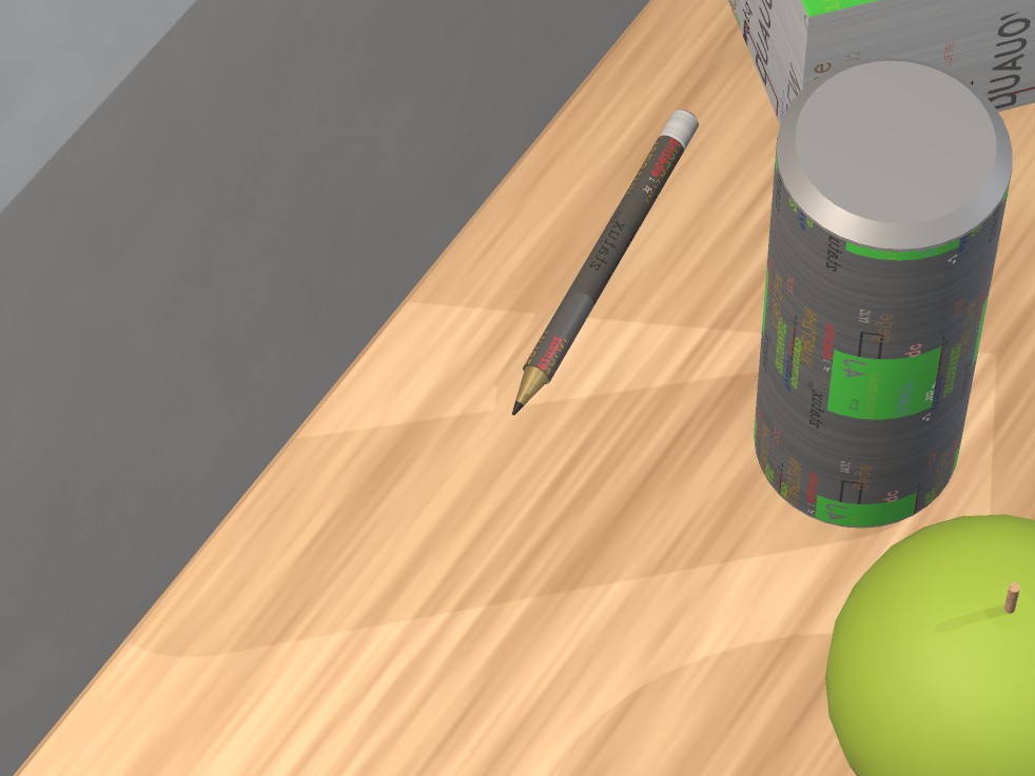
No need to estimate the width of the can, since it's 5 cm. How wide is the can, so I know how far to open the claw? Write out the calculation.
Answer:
True size ≈ 5.0 cm (given)
There's nothing to calculate: the width is 5.0 cm.
